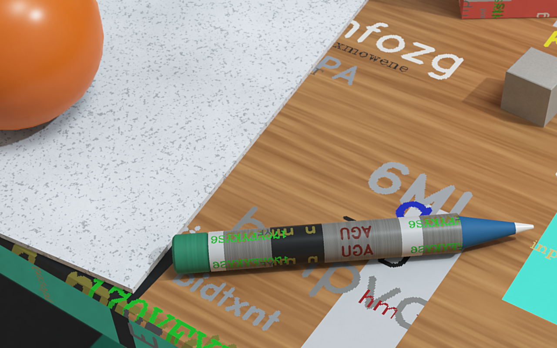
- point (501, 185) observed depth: 38.3 cm
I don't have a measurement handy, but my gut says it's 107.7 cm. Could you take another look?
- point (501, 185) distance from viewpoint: 38.3 cm
